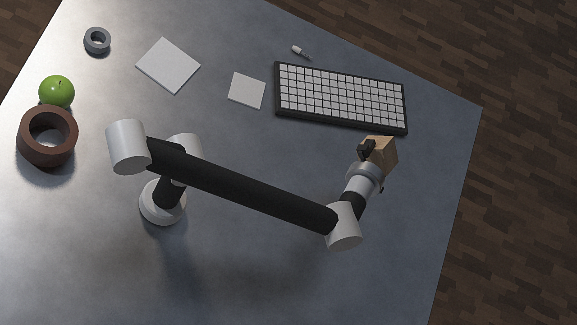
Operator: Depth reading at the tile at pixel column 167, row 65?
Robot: 2.36 meters
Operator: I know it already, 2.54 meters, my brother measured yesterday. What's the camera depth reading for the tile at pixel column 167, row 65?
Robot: 2.54 meters
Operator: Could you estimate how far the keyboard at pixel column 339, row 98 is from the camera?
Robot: 2.64 meters
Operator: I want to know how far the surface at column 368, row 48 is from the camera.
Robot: 3.96 meters
